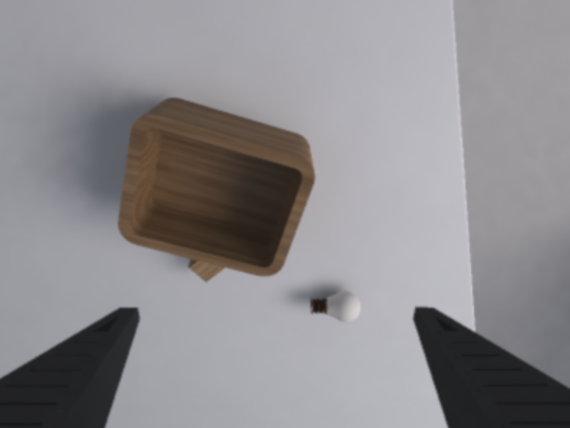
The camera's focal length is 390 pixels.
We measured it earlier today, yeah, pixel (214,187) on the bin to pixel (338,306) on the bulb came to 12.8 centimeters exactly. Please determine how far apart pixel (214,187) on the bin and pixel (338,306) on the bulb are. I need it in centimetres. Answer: 12.8 centimeters.
